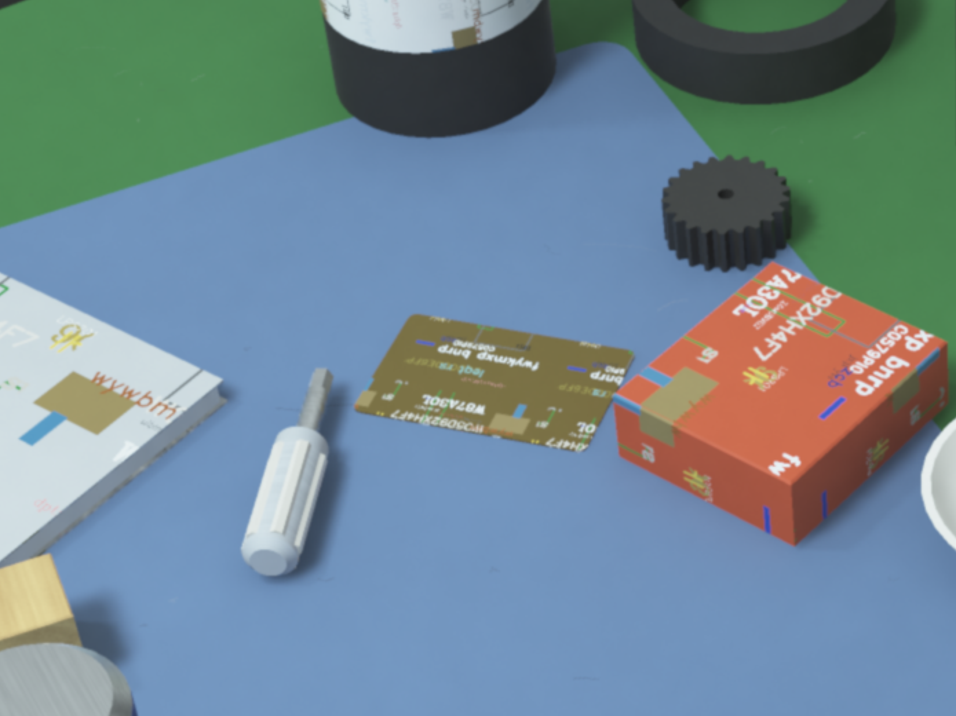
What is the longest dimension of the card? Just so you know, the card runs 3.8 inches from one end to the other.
3.8 inches.
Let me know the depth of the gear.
It's 47.5 inches away.
